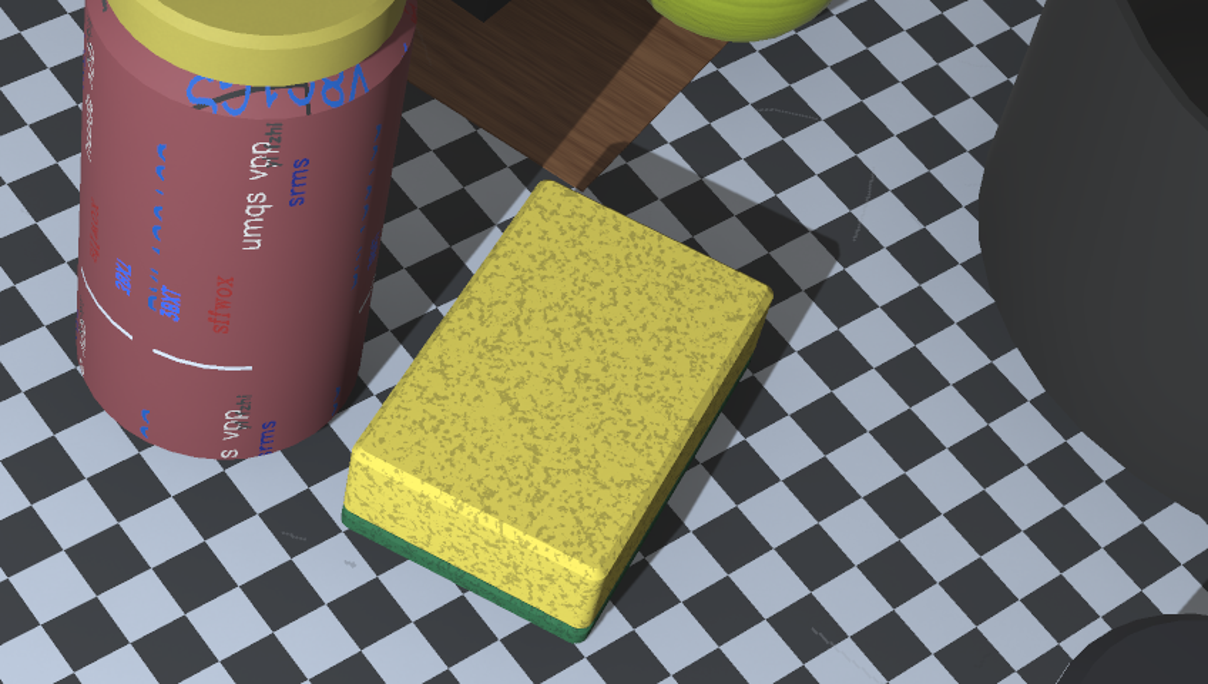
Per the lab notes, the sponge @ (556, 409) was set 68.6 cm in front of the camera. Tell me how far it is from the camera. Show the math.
Distance = 68.6 cm (given)
Answer: 68.6 cm
